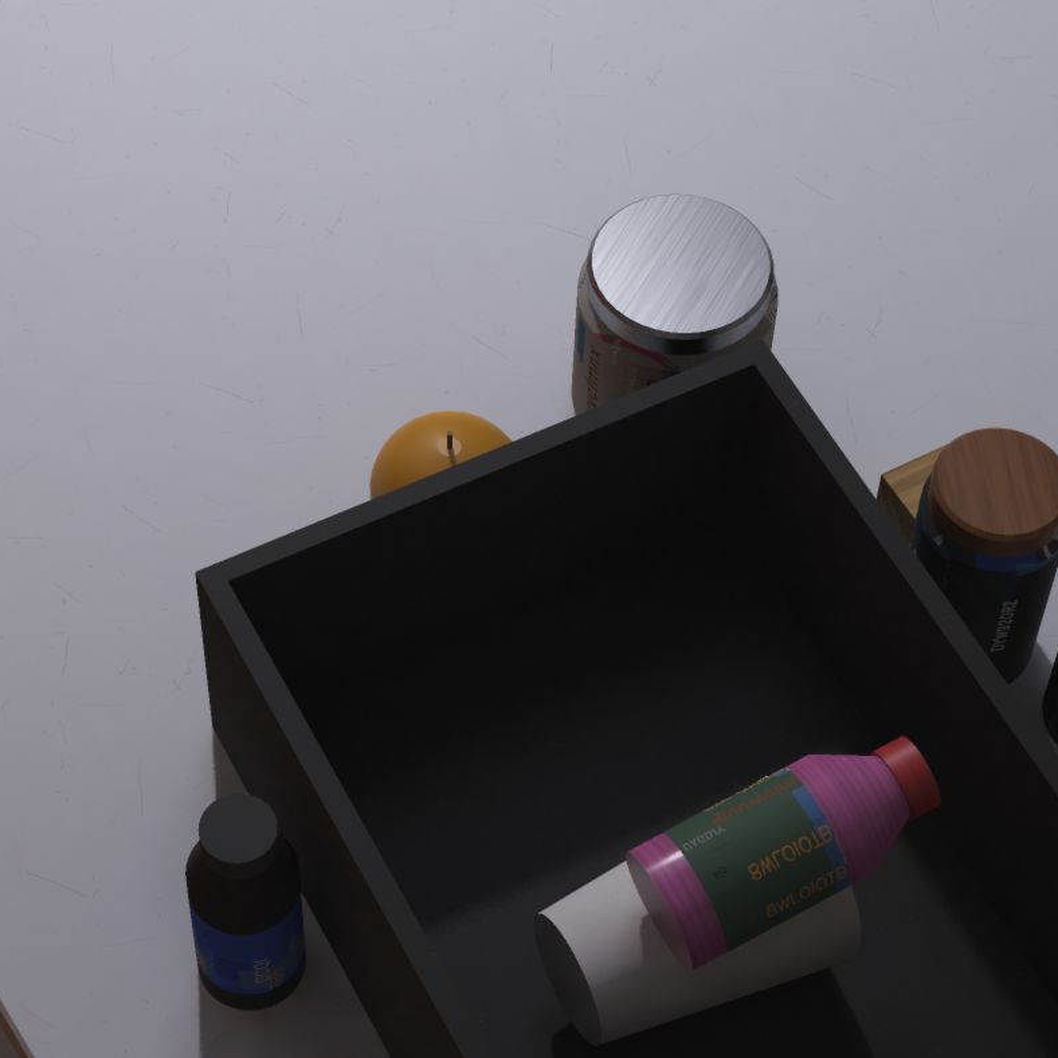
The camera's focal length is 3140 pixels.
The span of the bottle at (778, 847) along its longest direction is 12 cm.
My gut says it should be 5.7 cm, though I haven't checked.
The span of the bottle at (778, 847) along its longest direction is 12 cm.
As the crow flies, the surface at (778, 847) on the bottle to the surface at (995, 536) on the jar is 17.4 cm.
